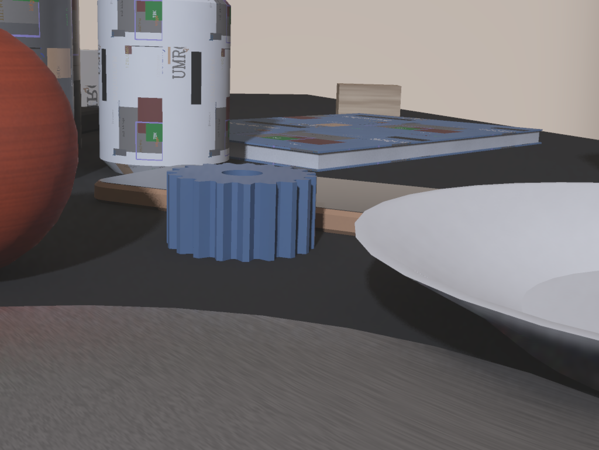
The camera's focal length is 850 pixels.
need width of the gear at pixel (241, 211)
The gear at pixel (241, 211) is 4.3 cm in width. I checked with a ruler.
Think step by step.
Physical size = 4.3 cm (given)
No estimate is needed, so the answer is 4.3 cm.
